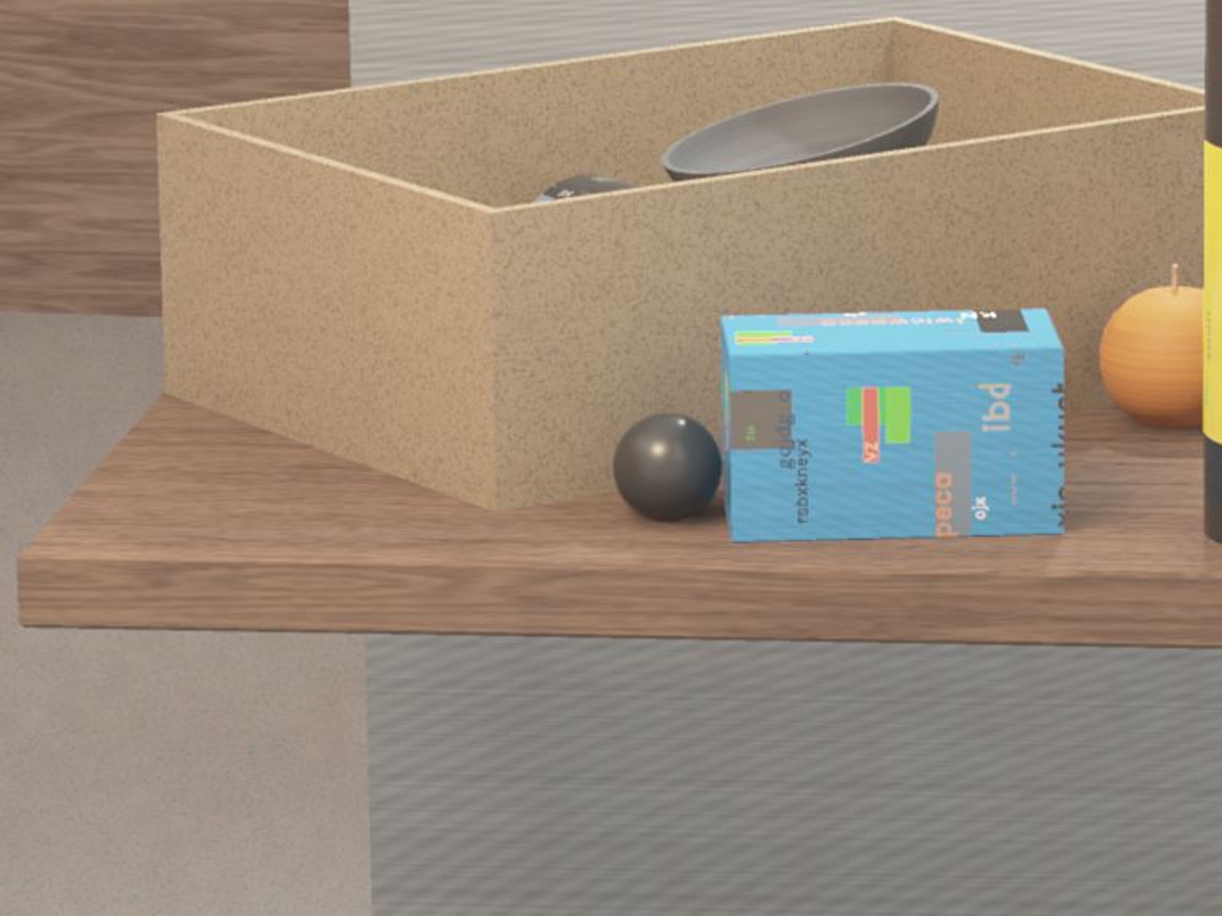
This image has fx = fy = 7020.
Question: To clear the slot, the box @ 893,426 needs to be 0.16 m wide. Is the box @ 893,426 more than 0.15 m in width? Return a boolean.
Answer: false

